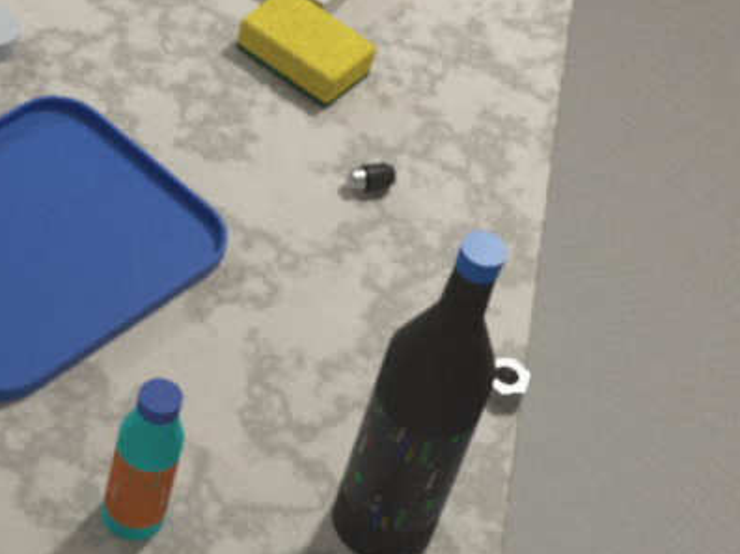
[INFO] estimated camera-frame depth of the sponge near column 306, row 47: 2 metres
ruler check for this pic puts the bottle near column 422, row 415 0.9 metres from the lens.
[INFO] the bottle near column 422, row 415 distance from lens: 0.9 metres
